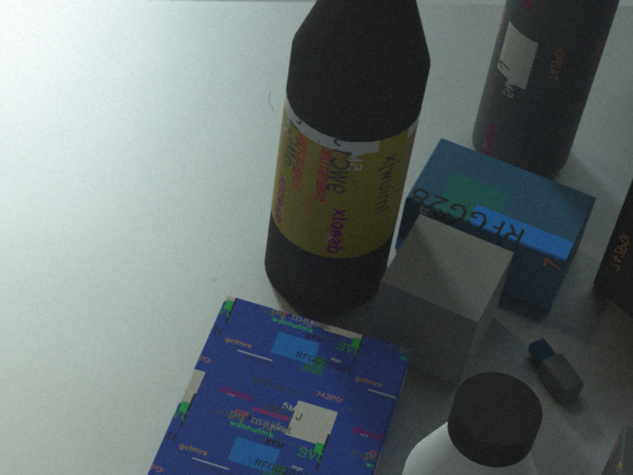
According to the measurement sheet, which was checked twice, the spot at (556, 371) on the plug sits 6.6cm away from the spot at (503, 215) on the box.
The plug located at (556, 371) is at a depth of 57.6cm.
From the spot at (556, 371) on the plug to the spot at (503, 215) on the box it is 6.6cm.
